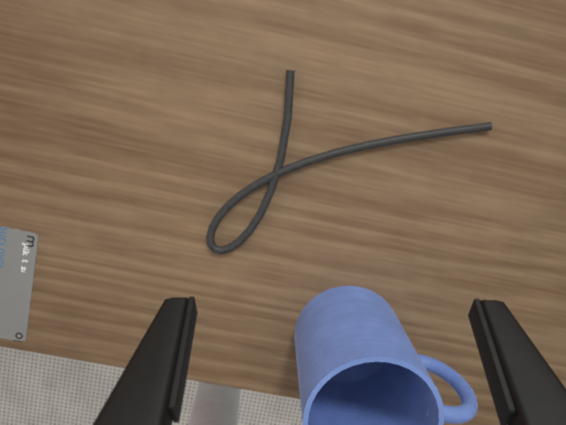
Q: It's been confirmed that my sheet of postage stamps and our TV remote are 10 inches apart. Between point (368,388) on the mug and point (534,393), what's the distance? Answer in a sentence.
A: The vector from point (368,388) on the mug to point (534,393) has a length of 11.8 inches.
